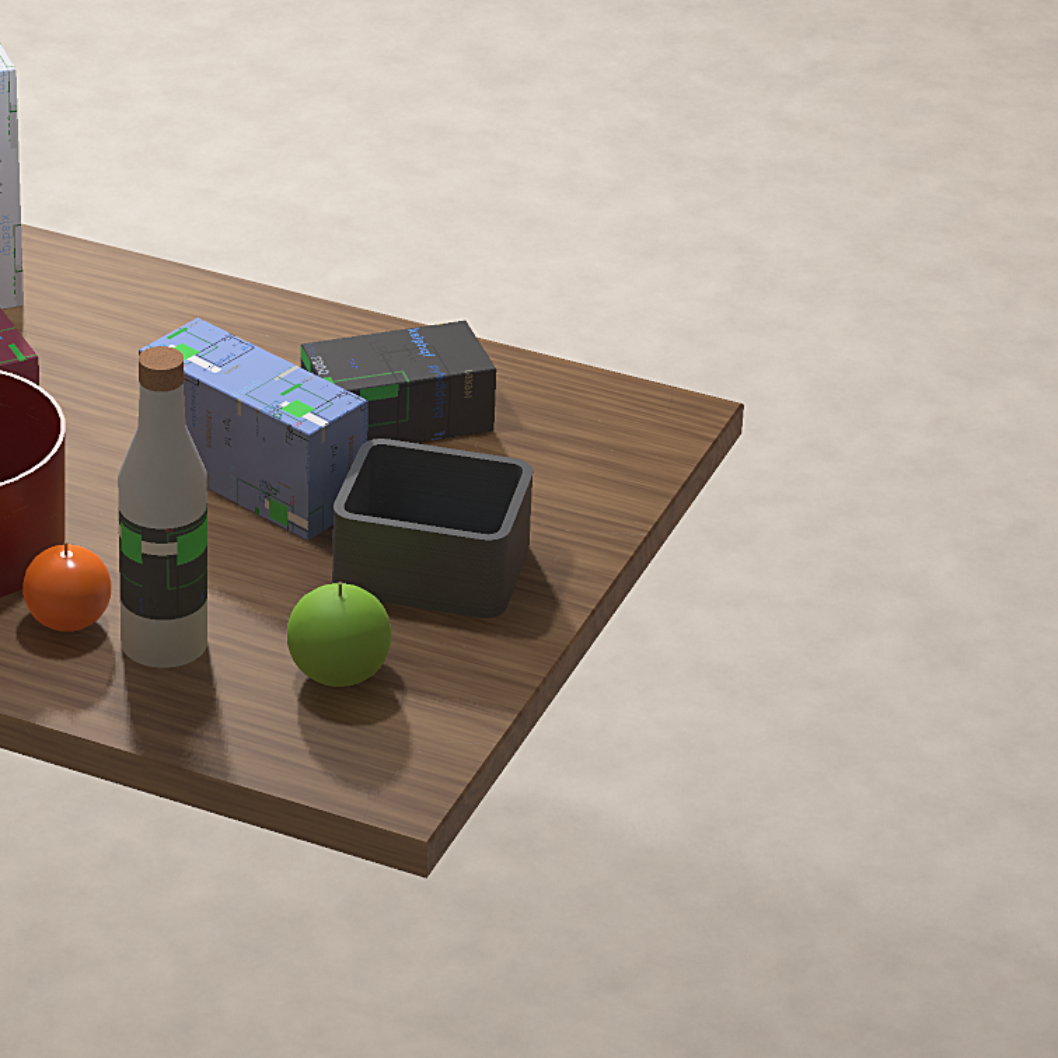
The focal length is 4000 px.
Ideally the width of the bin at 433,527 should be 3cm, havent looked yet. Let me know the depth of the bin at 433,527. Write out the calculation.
Real size ≈ 14.3 cm
Endpoints: (334, 513), (529, 542)
Apparent size = √((529 − 334)² + (542 − 513)²) = 197 px
Depth = focal length × real size ÷ apparent size = 4000 × 14.3 ÷ 197 = 290.4 cm
